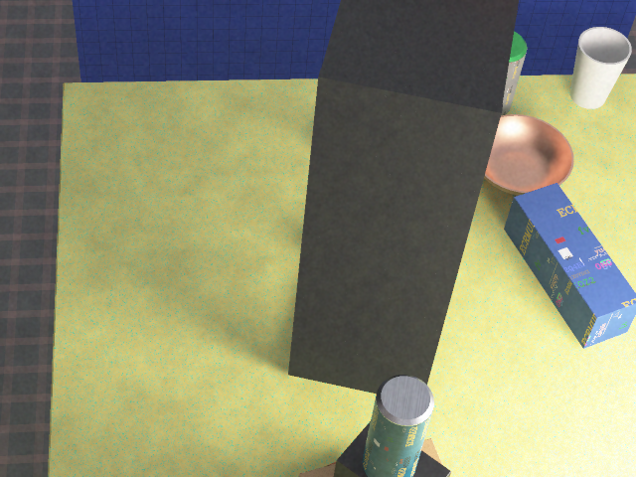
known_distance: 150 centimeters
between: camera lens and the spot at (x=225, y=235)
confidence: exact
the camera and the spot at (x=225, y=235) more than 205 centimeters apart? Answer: No
